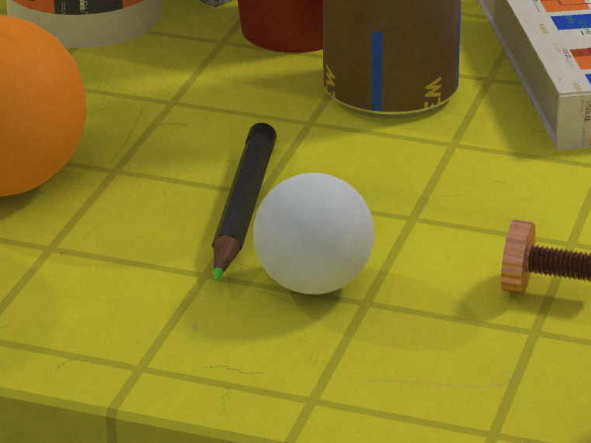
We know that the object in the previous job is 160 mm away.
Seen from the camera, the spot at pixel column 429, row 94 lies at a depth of 755 mm.
